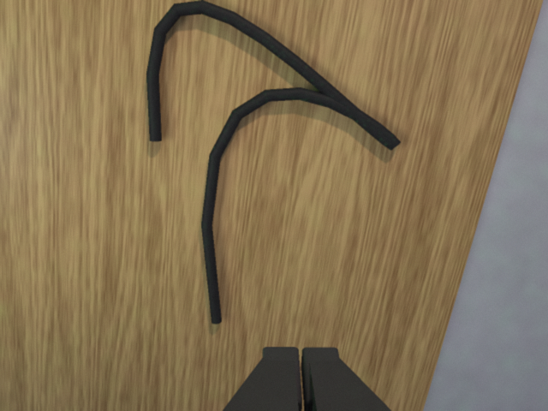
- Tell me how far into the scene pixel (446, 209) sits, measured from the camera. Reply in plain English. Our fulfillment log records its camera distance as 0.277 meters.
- It's 0.277 meters.
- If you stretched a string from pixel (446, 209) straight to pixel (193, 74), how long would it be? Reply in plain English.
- I get 0.164 meters.
